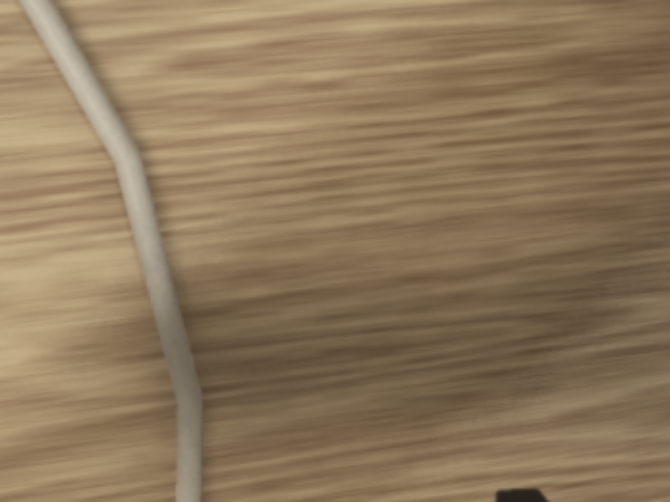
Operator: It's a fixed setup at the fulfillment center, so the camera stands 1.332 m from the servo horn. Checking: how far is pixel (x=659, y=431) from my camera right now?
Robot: Measured from the camera, pixel (x=659, y=431) is 0.185 m away.
